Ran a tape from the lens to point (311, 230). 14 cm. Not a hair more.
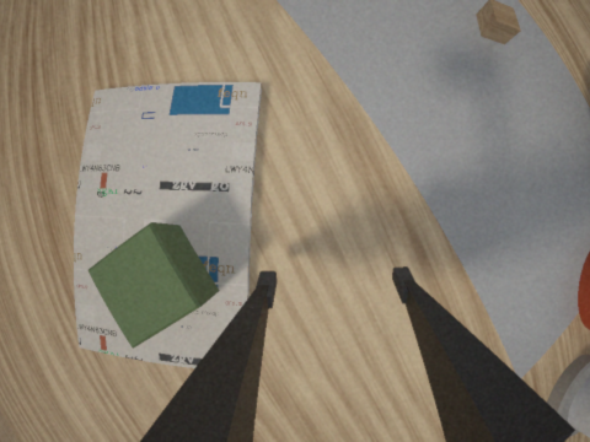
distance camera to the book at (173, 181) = 13 cm
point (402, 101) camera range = 14 cm
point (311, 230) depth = 14 cm
